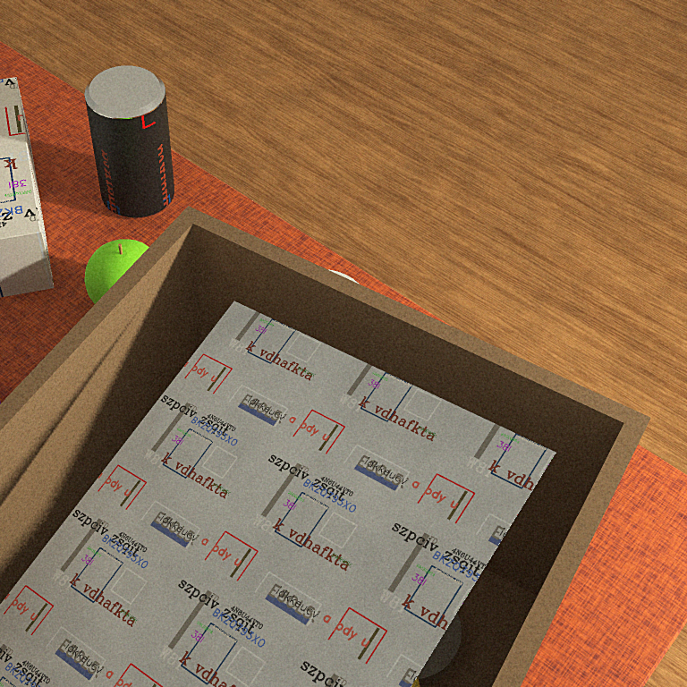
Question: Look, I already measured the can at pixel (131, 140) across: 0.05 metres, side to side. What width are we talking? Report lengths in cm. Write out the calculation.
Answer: Actual size ≈ 5.0 cm (as stated)
There's nothing to calculate: the width is 5.0 cm.
